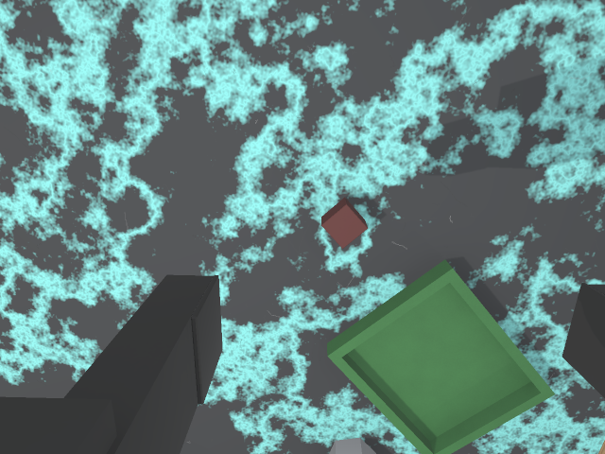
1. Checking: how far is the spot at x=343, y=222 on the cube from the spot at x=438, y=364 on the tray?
I get 12.3 centimetres.
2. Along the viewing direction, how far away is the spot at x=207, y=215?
Approximately 23.4 centimetres.
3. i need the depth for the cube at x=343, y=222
I'd estimate 21.1 centimetres.
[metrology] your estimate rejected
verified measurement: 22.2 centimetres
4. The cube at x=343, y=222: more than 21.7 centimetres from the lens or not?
Yes
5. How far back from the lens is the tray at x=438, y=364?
Depth: 26.6 centimetres.
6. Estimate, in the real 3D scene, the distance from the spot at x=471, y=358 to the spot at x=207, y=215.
20.6 centimetres
